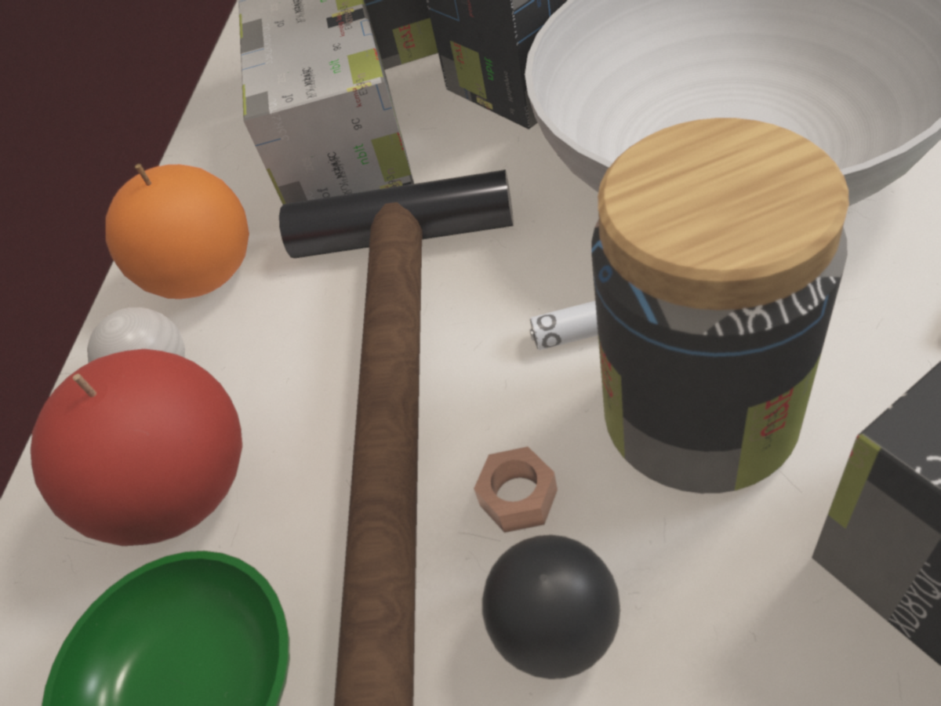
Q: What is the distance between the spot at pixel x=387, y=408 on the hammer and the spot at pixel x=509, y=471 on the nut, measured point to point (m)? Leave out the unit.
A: 0.051
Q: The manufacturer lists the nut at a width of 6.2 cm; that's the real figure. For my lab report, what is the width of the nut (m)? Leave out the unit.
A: 0.062
